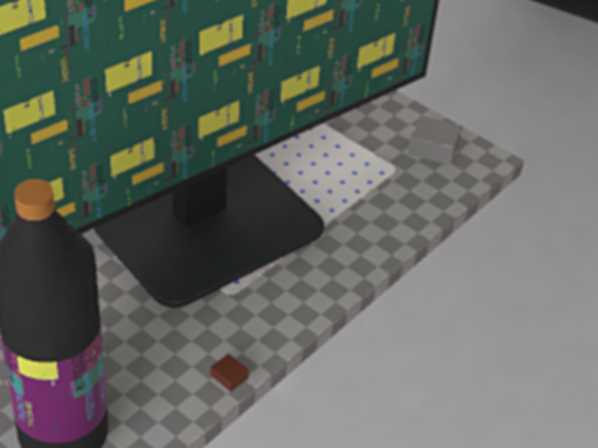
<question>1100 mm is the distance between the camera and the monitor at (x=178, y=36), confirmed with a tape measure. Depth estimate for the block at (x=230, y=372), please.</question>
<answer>Approximately 1154 mm.</answer>
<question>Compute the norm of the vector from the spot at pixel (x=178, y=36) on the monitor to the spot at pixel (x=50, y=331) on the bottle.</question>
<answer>Approximately 306 mm.</answer>
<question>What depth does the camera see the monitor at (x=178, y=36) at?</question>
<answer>1100 mm.</answer>
